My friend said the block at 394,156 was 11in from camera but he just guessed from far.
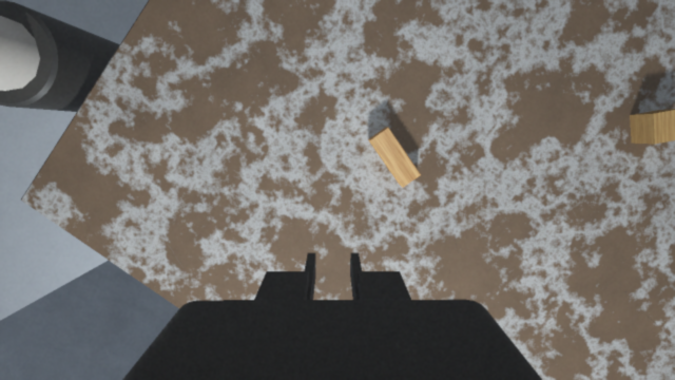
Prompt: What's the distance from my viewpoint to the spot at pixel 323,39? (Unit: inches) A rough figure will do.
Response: 13

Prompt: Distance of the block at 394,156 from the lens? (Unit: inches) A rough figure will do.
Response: 13

